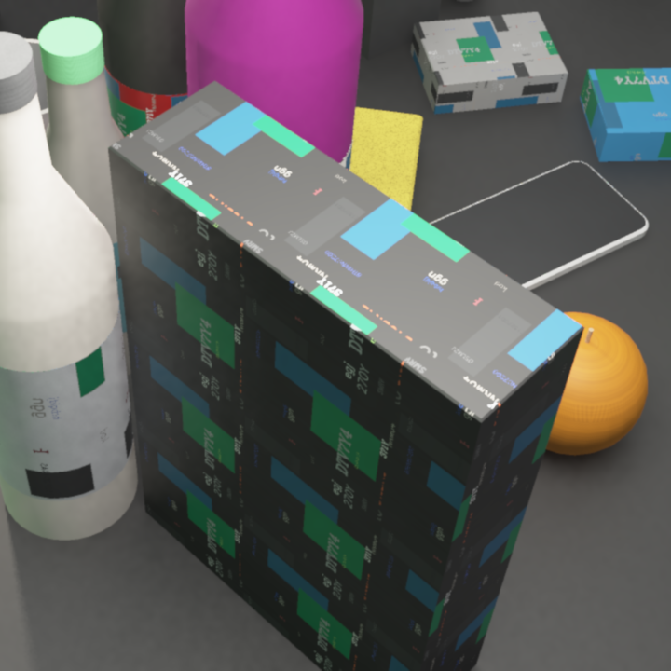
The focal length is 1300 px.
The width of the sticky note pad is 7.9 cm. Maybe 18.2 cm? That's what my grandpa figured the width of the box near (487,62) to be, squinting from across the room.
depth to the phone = 86.4 cm.
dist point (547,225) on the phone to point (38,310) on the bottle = 41.5 cm.
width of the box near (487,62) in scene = 10.3 cm.
